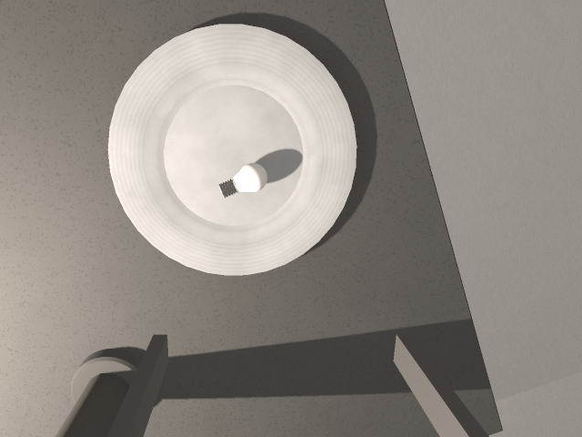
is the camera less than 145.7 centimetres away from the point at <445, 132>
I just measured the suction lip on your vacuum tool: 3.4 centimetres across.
Yes
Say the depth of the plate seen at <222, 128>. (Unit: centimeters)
39.1 centimetres
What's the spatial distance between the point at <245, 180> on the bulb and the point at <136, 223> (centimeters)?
12.8 centimetres
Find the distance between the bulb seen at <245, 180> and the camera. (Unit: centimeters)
37.8 centimetres
